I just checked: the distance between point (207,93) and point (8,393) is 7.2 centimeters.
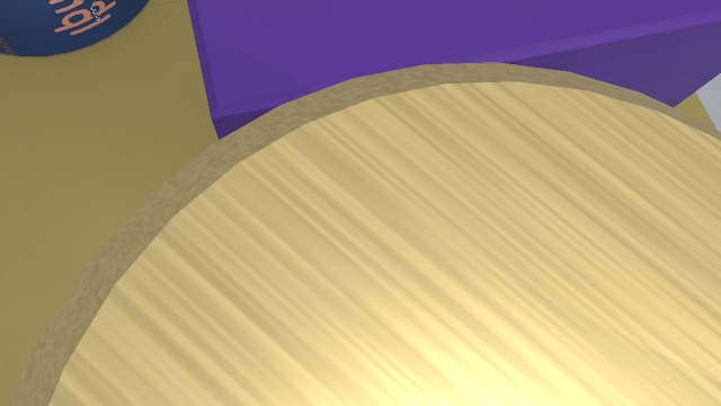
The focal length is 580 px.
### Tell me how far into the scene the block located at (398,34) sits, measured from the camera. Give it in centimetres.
7.4 centimeters

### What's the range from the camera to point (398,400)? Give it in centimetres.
2.9 centimeters

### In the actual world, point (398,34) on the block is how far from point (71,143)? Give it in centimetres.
7.7 centimeters

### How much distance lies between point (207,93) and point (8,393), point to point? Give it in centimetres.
7.2 centimeters

